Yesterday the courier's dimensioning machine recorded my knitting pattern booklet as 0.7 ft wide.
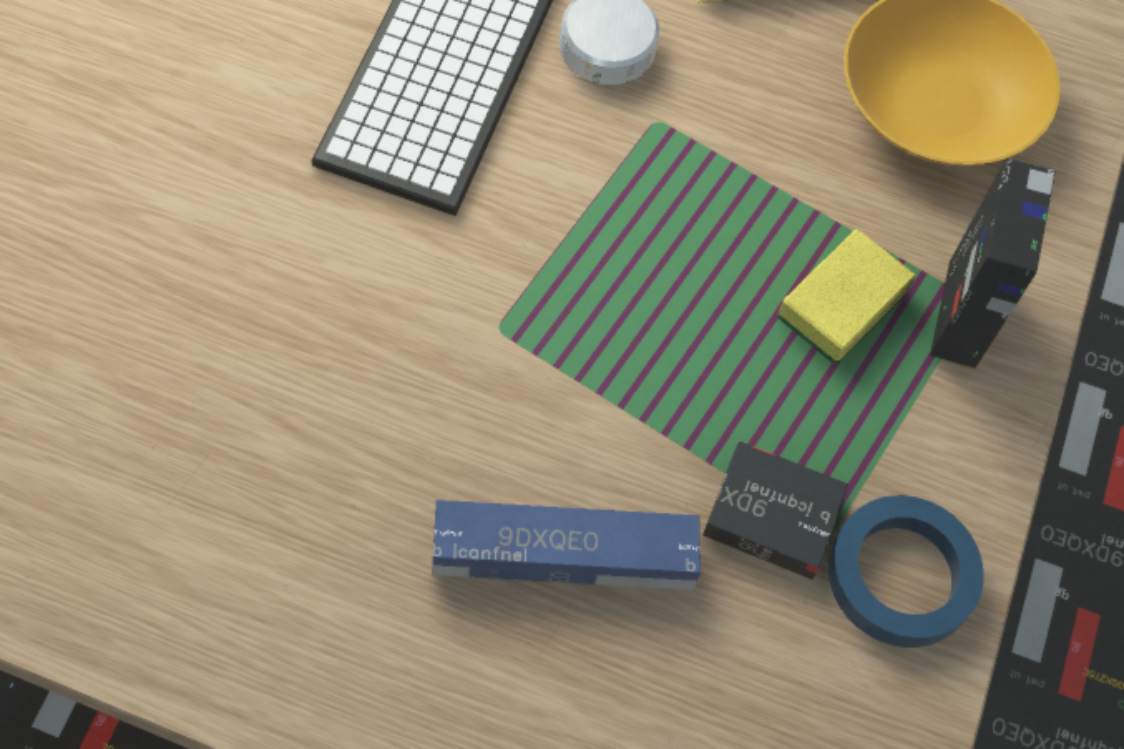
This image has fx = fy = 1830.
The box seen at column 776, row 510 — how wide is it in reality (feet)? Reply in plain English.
I'd estimate 0.3 ft.
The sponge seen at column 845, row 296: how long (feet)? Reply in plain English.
Approximately 0.3 ft.
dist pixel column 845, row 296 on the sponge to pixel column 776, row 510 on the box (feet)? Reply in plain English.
roughly 0.6 ft
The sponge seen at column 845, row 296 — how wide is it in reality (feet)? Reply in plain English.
0.2 ft
